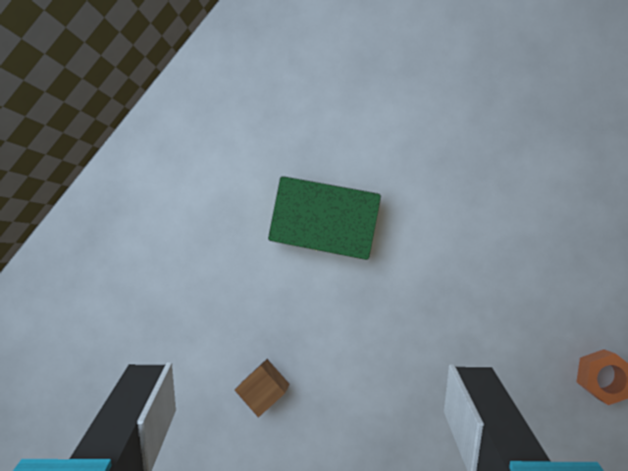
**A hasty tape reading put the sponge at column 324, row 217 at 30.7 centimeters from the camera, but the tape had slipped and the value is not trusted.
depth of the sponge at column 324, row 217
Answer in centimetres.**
42.2

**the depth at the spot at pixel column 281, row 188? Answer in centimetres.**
42.7

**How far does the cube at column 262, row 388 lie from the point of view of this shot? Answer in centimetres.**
42.8

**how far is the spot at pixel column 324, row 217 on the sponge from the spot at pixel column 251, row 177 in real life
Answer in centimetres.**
9.4

